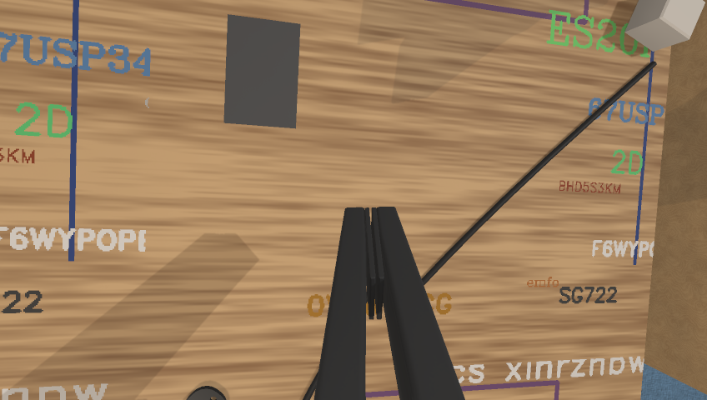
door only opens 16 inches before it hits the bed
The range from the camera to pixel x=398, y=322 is 5 inches.
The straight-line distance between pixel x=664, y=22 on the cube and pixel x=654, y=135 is 3 inches.
